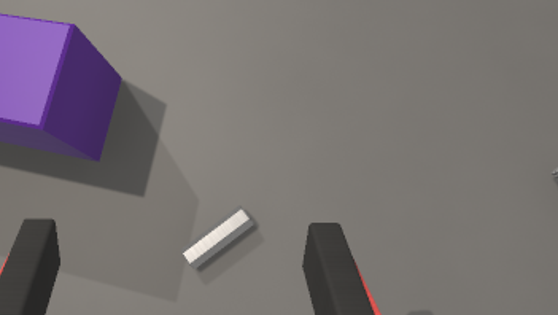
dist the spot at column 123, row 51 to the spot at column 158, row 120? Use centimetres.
4 centimetres.
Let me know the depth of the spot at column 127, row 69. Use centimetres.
24 centimetres.
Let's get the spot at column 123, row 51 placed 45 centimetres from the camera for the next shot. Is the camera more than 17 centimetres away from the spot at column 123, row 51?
Yes.
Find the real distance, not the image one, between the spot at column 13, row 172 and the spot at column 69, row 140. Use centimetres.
6 centimetres.
